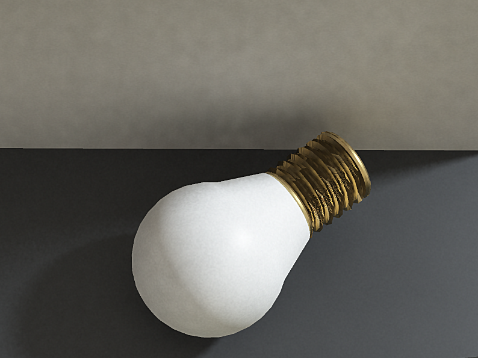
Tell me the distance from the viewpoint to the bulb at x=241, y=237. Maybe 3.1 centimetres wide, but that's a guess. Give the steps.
Physical size ≈ 3.8 cm
Edge pixels: (198, 183), (292, 265)
Apparent size = sqrt((292 - 198)^2 + (265 - 183)^2) = 125 px
Focal length ≈ 1620 px
Depth = focal length * physical size / apparent size = 1620 * 3.8 / 125 = 49.2 cm
